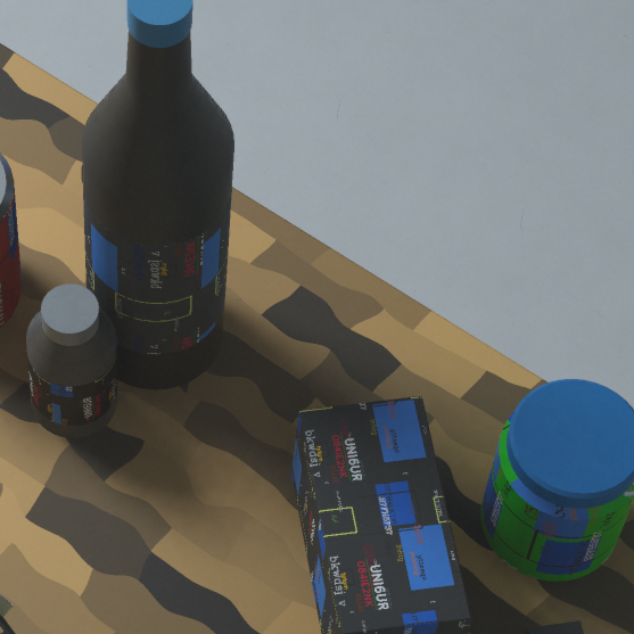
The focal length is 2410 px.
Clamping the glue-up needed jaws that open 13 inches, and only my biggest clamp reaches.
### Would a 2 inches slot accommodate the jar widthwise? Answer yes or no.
No

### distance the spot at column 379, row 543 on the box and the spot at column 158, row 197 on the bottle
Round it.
8 inches

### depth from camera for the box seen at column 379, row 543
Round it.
48 inches

